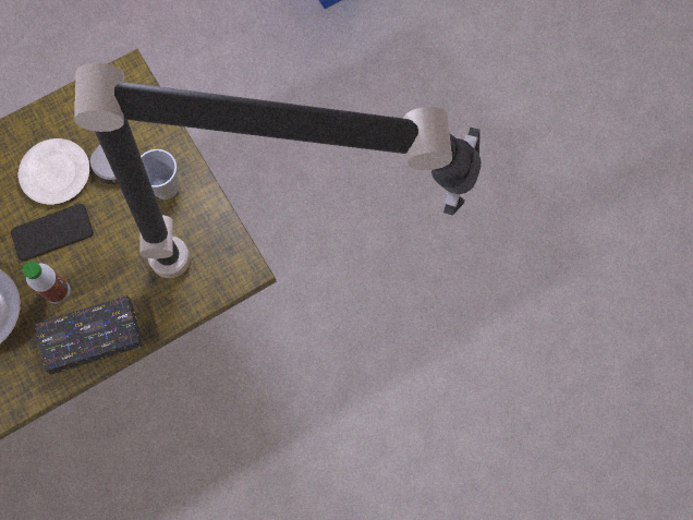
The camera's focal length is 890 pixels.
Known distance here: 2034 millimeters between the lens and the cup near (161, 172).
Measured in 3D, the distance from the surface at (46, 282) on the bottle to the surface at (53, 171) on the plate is 328 millimeters.
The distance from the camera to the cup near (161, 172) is 2034 millimeters.
